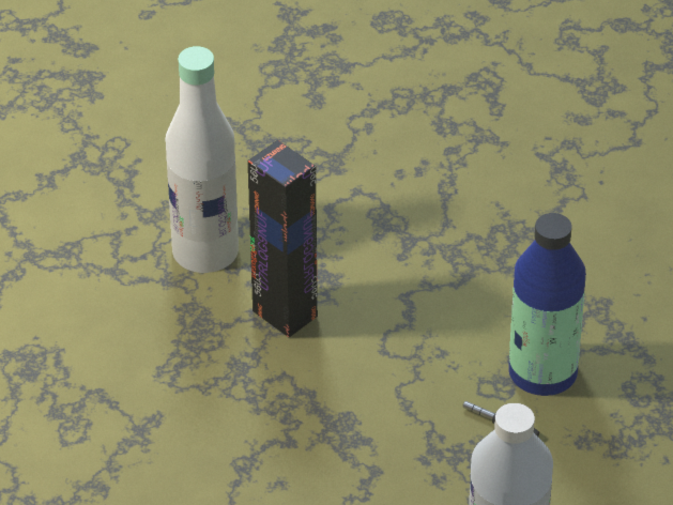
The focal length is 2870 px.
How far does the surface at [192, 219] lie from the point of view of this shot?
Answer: 2.52 meters
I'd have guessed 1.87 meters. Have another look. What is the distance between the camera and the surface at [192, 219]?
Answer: 2.52 meters
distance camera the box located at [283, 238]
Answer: 2.43 meters
